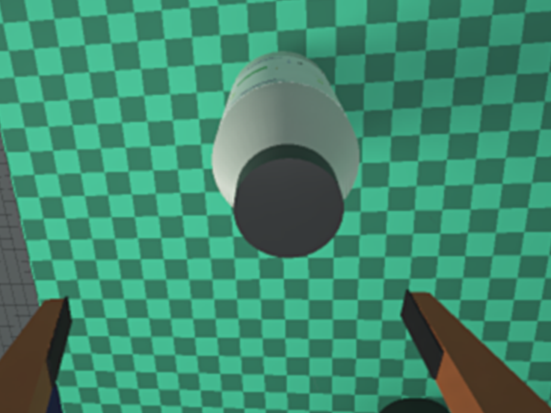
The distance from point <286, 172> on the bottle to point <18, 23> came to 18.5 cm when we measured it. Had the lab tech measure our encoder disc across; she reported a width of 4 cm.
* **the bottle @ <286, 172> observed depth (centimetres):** 14.2
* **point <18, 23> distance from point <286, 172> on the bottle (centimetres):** 18.5
